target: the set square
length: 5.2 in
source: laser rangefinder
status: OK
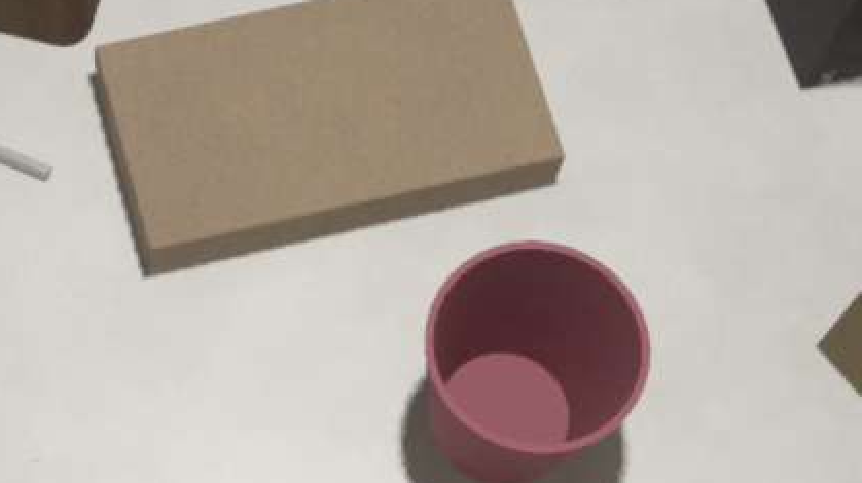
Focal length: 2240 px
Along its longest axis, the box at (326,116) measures 6.5 in.
